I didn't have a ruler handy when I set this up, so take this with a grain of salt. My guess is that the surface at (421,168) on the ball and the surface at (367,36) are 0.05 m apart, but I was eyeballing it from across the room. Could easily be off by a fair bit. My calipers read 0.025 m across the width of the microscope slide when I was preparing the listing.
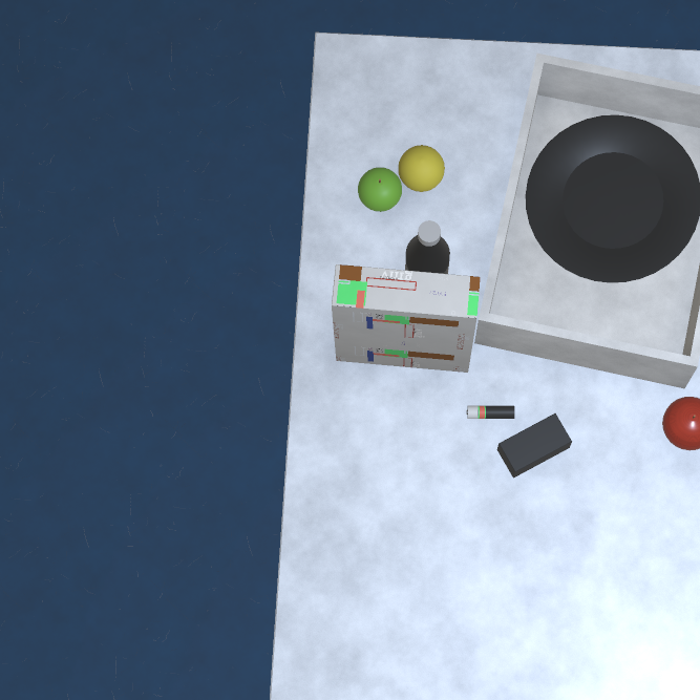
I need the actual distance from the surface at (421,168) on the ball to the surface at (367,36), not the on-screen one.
0.25 m.
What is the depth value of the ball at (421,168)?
2.82 m.
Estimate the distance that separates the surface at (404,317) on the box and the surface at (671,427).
0.42 m.
